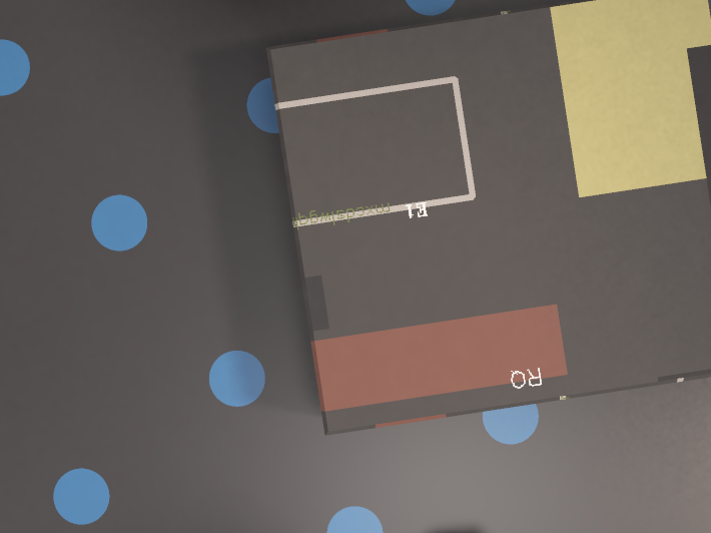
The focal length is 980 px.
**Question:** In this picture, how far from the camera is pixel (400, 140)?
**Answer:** approximately 193 mm

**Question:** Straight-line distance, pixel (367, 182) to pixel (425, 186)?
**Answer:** approximately 11 mm

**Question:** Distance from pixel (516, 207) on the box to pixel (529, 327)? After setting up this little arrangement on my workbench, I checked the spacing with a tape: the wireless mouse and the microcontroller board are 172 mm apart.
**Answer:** approximately 24 mm

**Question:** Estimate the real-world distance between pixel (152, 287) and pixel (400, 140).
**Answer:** approximately 67 mm

